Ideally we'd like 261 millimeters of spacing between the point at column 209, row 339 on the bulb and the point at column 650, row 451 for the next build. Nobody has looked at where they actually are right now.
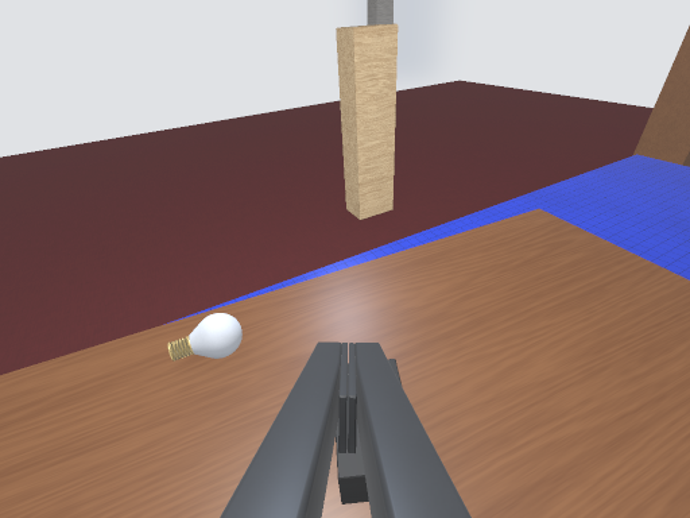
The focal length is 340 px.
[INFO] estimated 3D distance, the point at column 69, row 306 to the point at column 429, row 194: 1937 millimeters.
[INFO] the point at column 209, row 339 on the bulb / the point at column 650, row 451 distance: 263 millimeters.
